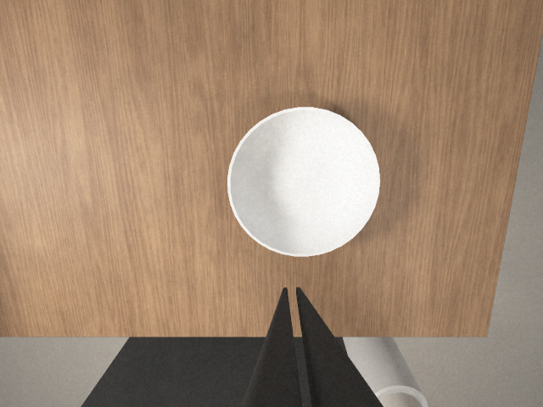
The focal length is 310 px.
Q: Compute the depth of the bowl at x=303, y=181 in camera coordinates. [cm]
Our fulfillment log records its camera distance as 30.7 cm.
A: 30.7 cm
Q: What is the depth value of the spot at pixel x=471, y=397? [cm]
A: 130.3 cm
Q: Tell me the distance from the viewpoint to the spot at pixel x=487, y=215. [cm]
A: 31.5 cm
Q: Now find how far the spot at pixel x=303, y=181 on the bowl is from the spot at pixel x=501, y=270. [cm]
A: 121.2 cm
